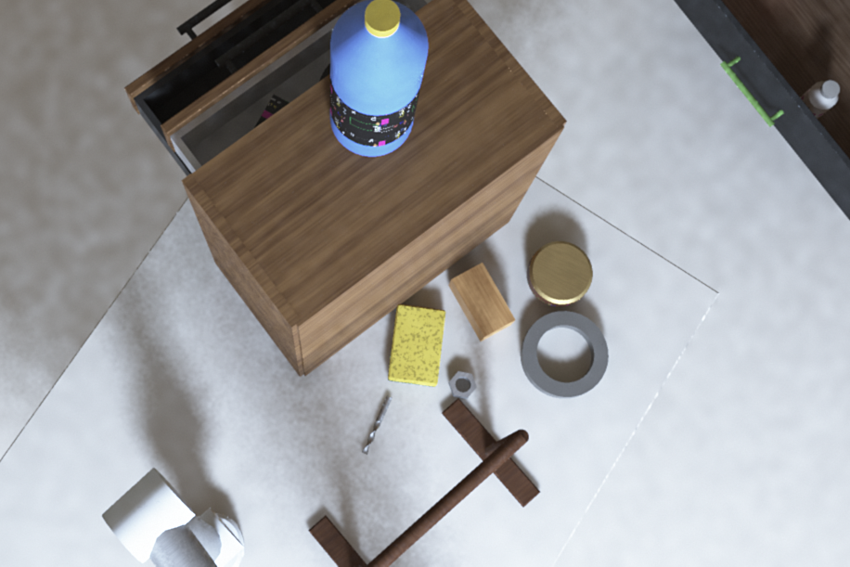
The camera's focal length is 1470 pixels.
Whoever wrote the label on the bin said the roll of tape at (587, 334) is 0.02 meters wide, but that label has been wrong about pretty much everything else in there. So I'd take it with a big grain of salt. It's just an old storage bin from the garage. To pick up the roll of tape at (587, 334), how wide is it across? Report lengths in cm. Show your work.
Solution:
Depth ≈ 194.3 cm
Edge pixels: (534, 324), (595, 386)
Size in pixels = sqrt((595 - 534)^2 + (386 - 324)^2) = 87 px
Physical size = depth * size in pixels / focal length = 194.3 * 87 / 1470 = 11.5 cm
